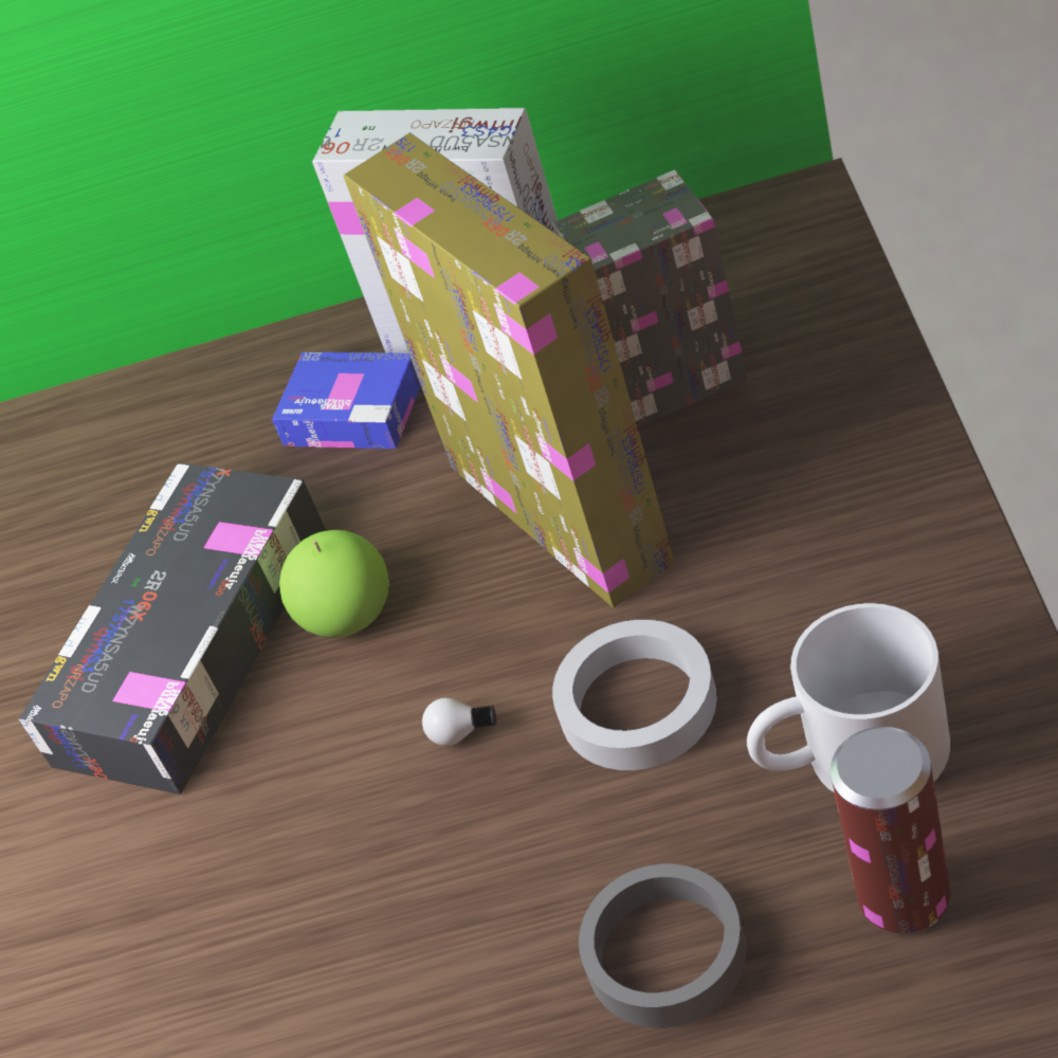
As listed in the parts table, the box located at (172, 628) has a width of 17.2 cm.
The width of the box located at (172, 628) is 17.2 cm.
